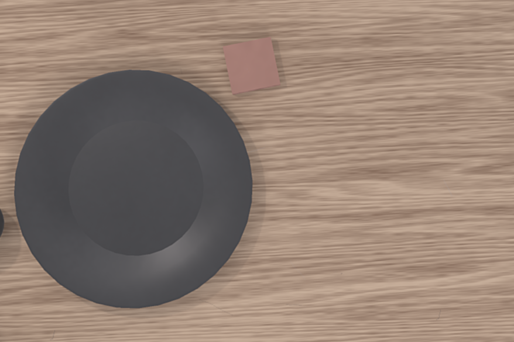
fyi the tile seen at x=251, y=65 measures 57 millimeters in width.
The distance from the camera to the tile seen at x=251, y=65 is 1048 millimeters.
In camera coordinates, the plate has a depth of 1040 millimeters.
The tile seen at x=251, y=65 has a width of 57 millimeters.
